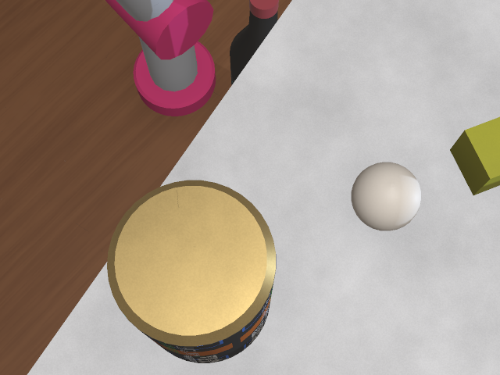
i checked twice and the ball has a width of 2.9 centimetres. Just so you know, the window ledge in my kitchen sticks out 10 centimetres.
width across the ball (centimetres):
2.9
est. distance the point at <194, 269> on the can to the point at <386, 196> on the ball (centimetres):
10.1
